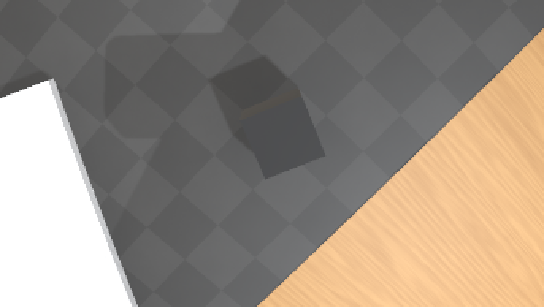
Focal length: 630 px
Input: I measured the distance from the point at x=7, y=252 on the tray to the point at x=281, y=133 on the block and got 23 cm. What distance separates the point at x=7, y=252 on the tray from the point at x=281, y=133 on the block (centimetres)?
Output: It's 23 cm.
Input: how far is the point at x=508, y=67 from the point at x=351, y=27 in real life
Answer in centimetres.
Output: Straight line: 89.6 cm.
